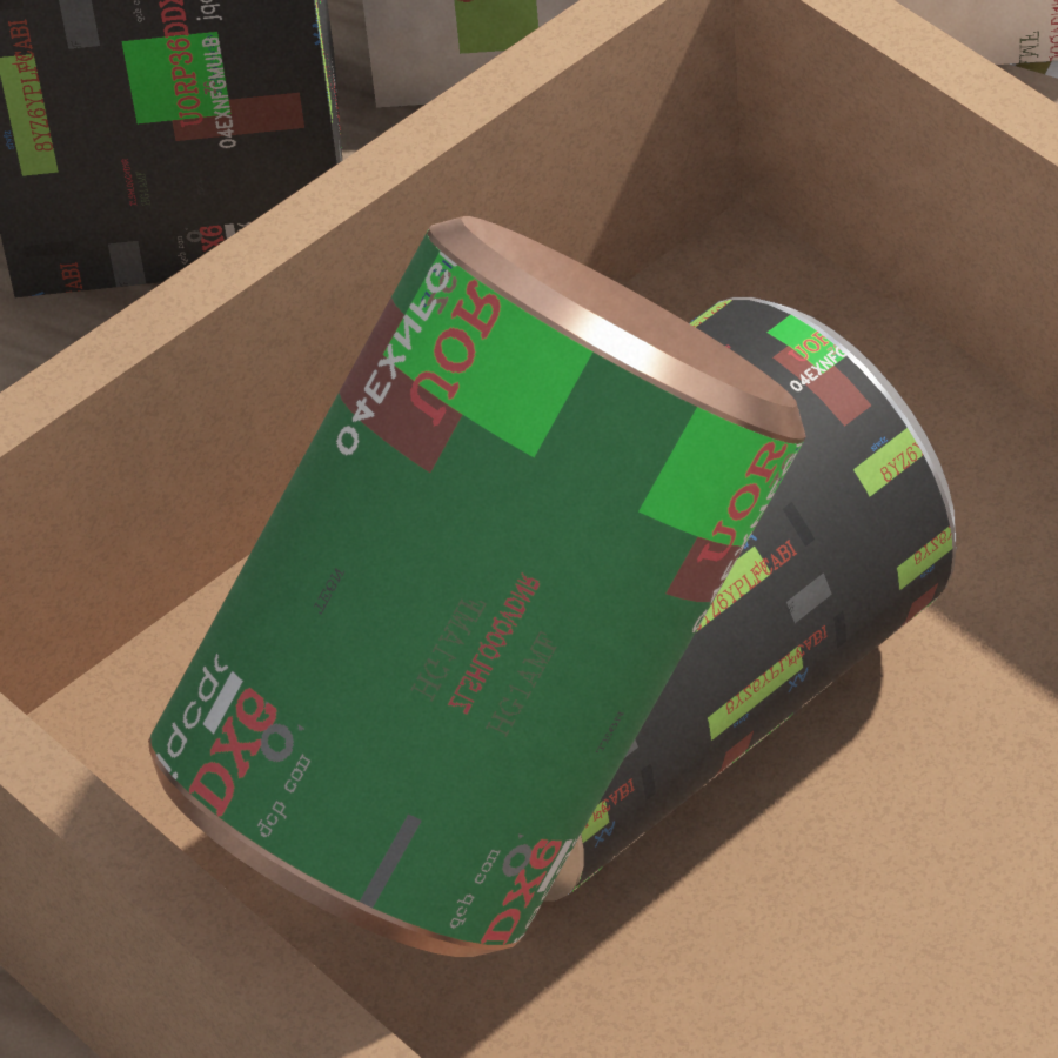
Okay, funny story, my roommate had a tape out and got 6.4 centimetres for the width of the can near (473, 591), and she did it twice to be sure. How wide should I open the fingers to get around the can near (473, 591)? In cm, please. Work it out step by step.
Actual size = 6.4 cm (given)
No estimate is needed, so the answer is 6.4 cm.
